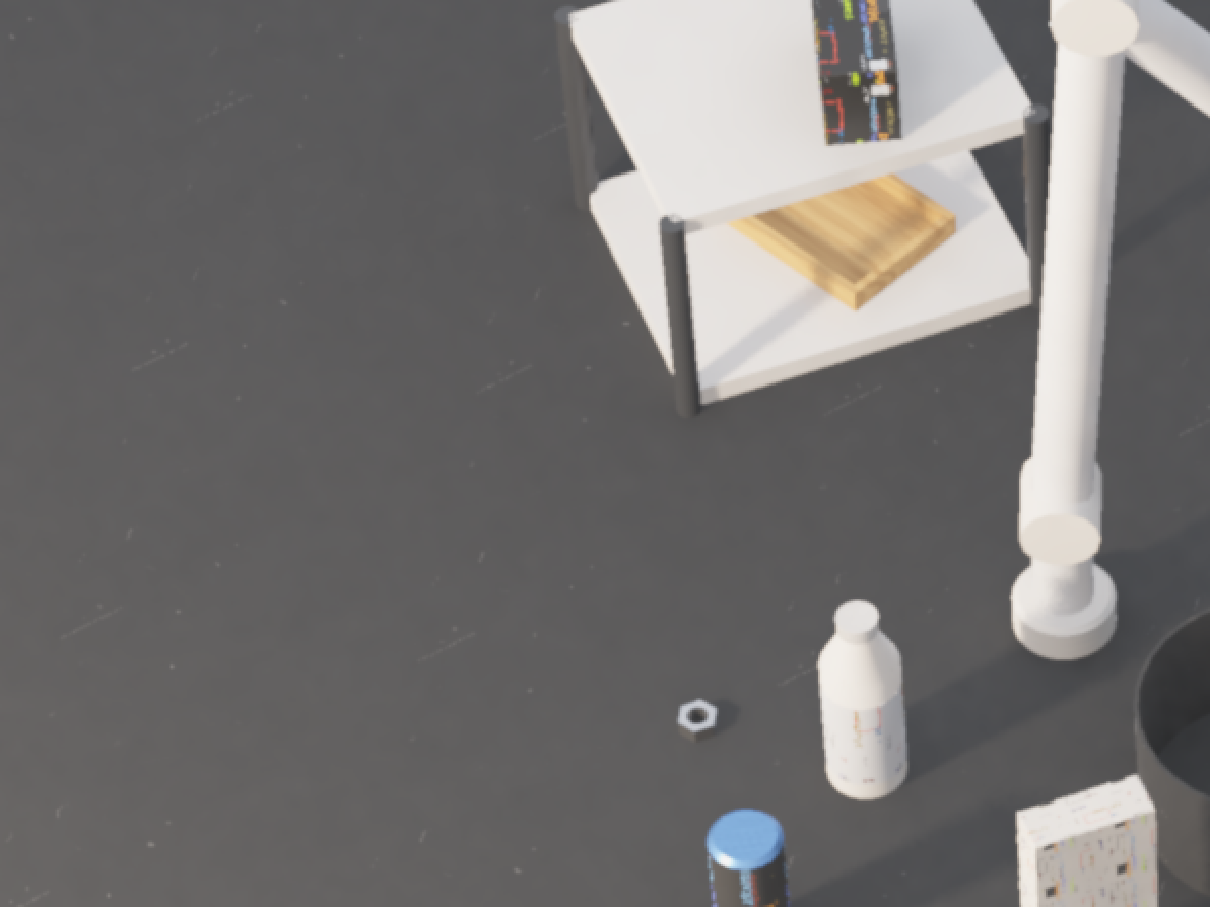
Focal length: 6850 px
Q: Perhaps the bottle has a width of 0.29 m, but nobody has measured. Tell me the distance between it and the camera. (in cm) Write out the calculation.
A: Actual span: about 5.7 cm
Edge pixels: (824, 702), (903, 696)
Span in pixels = sqrt((903 - 824)^2 + (702 - 696)^2) = 79 px
Depth = focal length * actual span / span in pixels = 6850 * 5.7 / 79 = 494.2 cm
